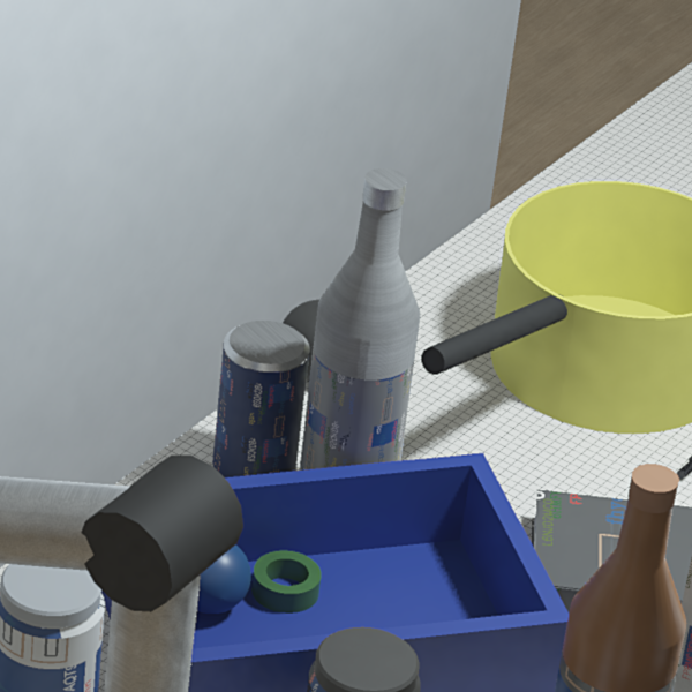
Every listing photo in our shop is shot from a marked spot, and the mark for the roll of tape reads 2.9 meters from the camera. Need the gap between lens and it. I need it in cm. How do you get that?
Distance: about 290.0 cm (your figure)
No estimate is needed, so the answer is 290.0 cm.
